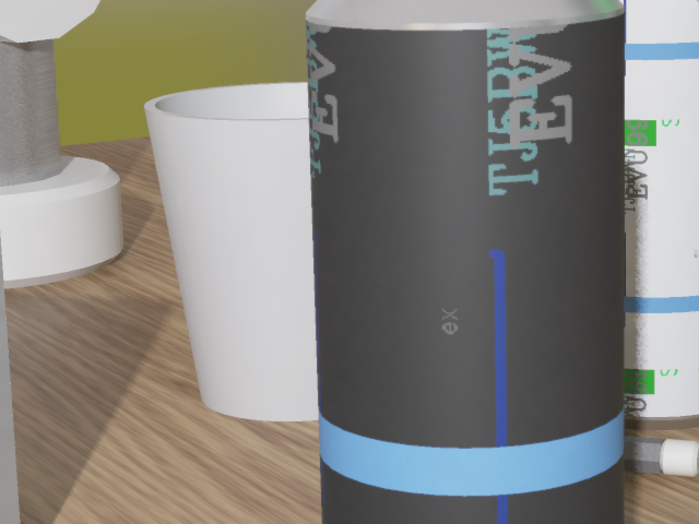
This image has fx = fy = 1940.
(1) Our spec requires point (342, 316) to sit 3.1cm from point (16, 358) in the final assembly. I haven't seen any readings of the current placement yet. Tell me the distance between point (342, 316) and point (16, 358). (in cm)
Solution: 31.5
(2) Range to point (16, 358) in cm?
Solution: 61.6
